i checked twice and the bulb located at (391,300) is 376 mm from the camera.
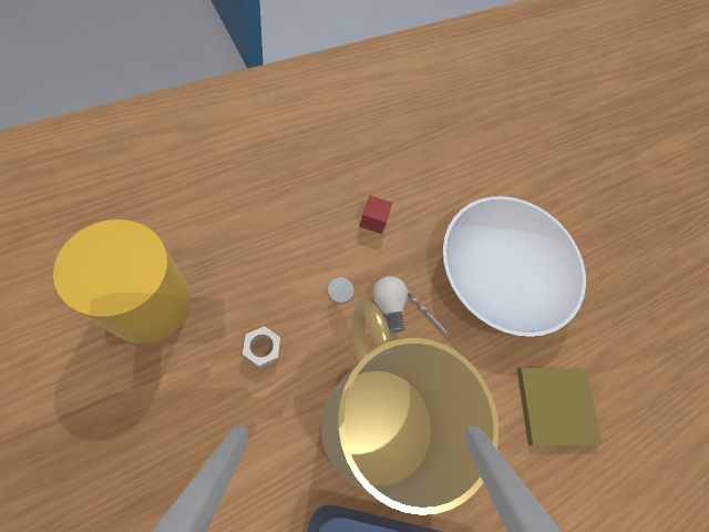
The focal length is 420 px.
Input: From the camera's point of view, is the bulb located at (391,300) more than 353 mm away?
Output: Yes.
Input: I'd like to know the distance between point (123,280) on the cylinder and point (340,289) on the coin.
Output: 182 mm
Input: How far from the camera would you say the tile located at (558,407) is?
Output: It's 384 mm away.
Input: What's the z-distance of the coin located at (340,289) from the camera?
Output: The depth is 400 mm.
